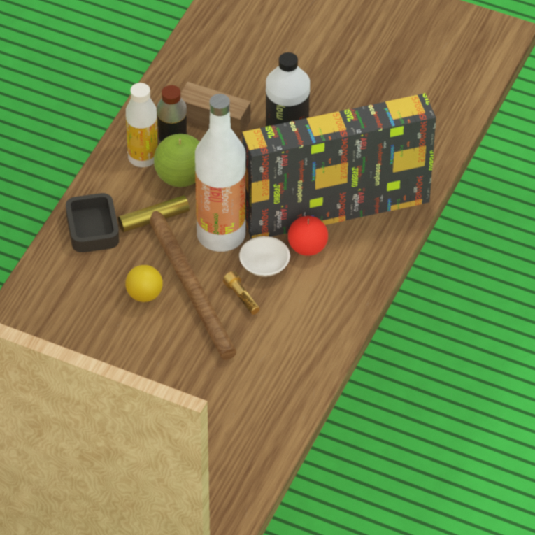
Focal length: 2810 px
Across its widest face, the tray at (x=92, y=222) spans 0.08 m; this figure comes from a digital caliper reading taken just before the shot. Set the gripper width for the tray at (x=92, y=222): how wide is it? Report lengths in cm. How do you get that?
Actual span ≈ 8.0 cm (given)
No estimate is needed, so the answer is 8.0 cm.
